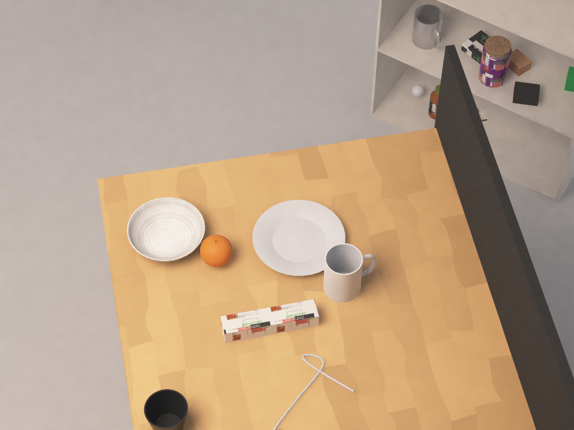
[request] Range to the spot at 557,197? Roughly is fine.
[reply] 4.1 m
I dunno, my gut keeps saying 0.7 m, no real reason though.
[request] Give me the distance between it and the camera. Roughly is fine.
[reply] 4.1 m
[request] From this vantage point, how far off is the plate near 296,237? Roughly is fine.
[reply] 3.1 m
